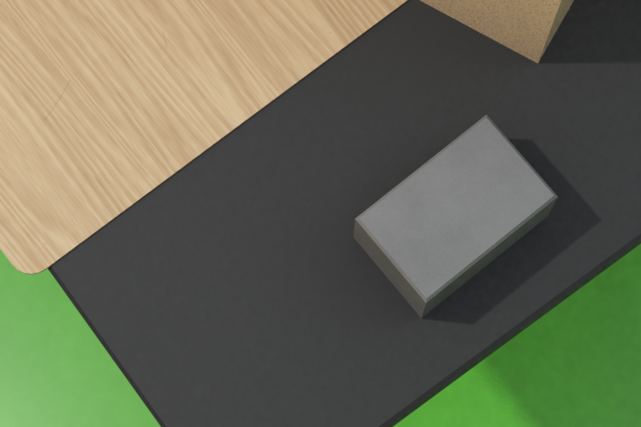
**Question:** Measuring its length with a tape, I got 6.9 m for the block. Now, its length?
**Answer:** 6.9 m can't be right. It looks like about 0.084 m.

